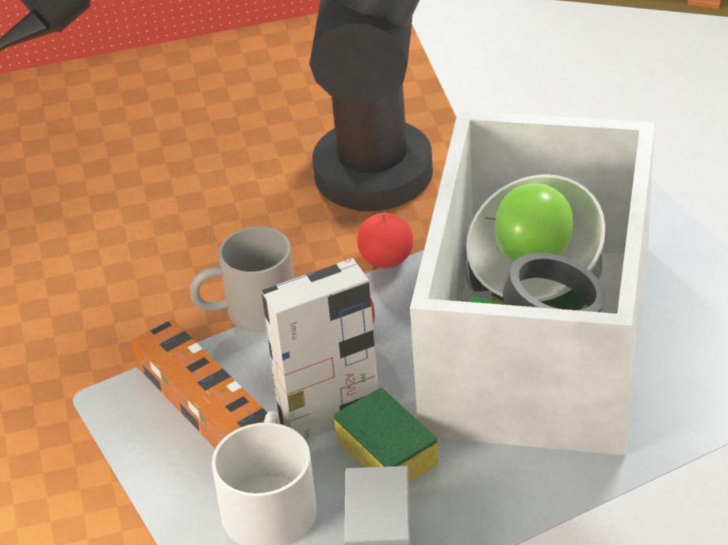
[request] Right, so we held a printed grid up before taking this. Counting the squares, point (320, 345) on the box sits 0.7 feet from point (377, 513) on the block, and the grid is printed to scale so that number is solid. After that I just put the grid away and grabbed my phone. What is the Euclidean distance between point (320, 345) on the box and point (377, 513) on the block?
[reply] 0.7 feet
